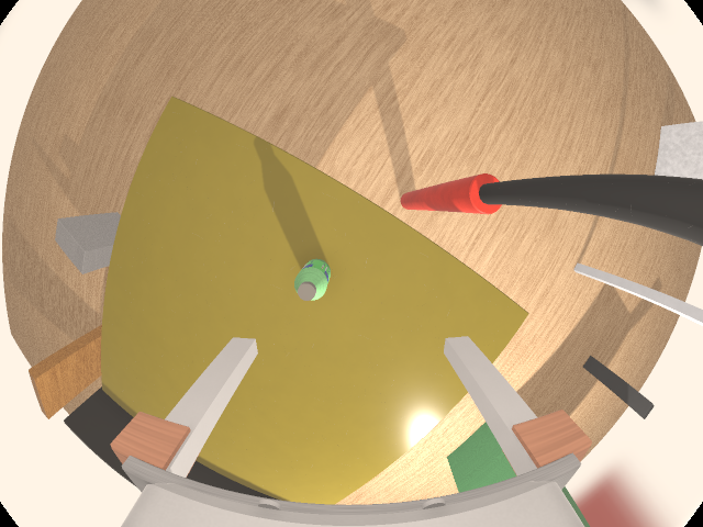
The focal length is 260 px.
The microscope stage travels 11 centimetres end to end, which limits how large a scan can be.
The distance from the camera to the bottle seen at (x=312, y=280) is 44.4 centimetres.
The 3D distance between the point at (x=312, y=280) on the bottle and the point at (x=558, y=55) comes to 228.3 centimetres.
